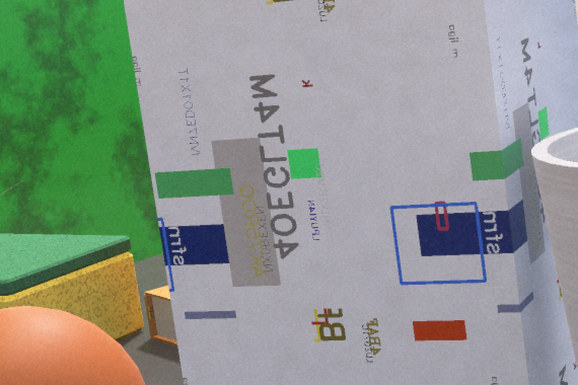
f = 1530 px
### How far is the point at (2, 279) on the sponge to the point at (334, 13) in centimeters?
29.4 centimeters

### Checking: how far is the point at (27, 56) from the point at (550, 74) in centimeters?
78.4 centimeters

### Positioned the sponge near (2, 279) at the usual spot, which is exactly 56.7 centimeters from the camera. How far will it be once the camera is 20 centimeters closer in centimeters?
36.7 centimeters

